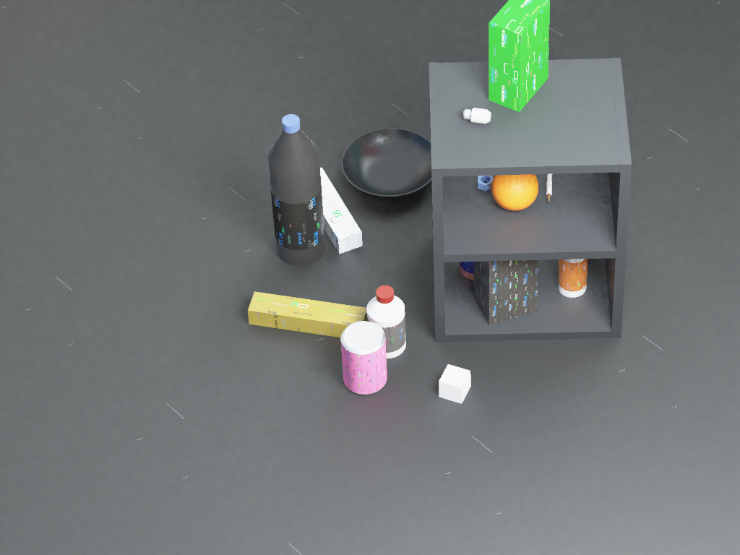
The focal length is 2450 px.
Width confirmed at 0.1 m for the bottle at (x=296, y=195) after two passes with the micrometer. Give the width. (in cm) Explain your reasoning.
Actual size = 10.0 cm (given)
So the width is 10.0 cm.
